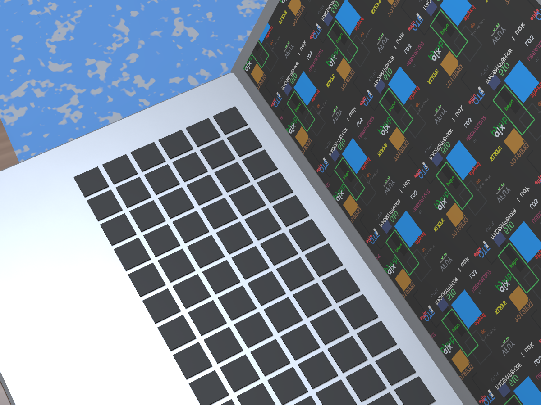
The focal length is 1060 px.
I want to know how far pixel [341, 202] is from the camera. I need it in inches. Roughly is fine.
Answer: That's 25 in.
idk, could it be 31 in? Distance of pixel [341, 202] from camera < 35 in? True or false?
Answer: True.
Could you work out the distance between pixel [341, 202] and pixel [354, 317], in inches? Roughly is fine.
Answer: Straight line: 3 in.
